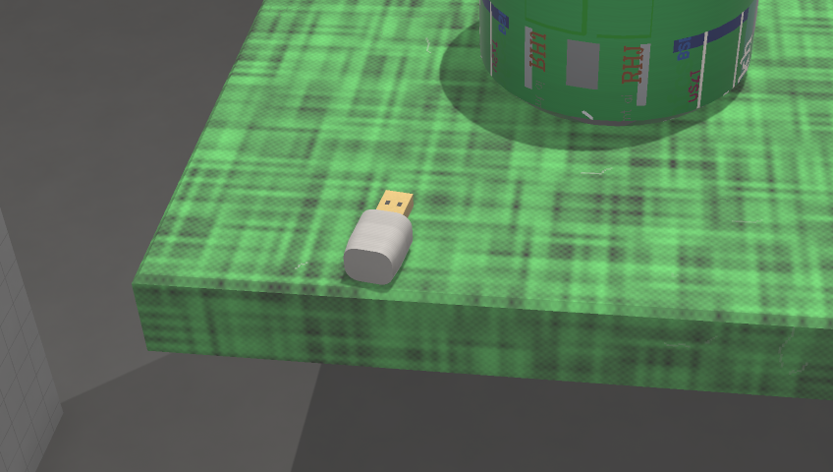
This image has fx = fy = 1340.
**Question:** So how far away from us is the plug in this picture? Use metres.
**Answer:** Roughly 0.358 meters

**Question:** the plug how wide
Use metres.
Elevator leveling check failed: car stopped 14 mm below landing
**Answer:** Roughly 0.016 meters

